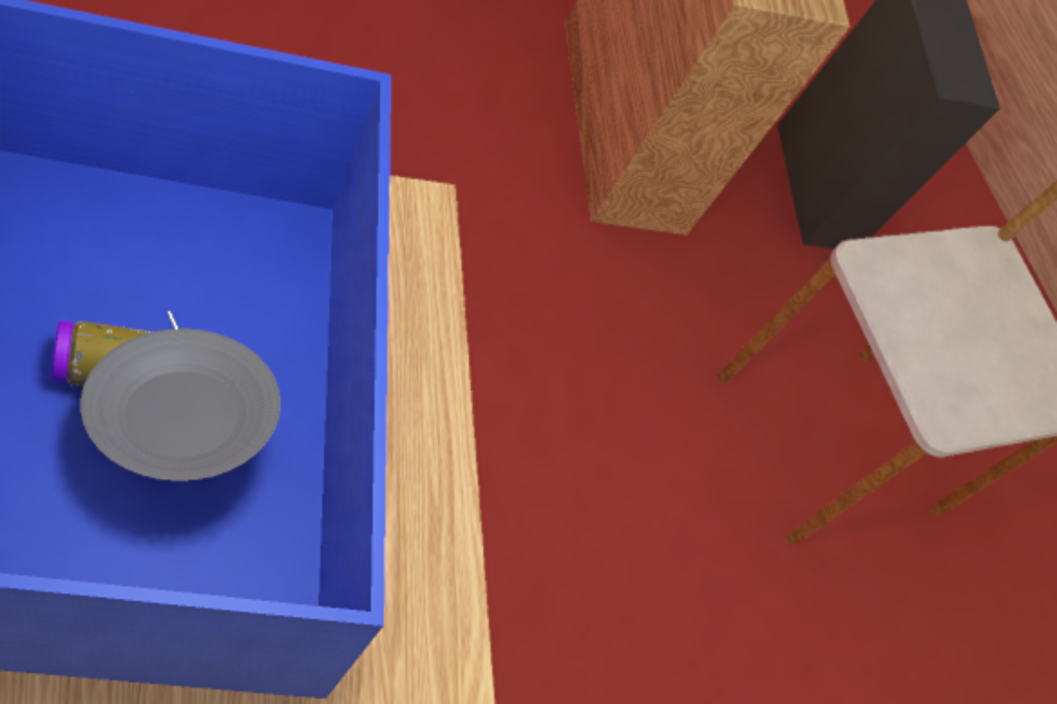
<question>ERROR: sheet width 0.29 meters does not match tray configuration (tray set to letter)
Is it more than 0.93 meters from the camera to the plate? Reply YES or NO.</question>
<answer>YES</answer>
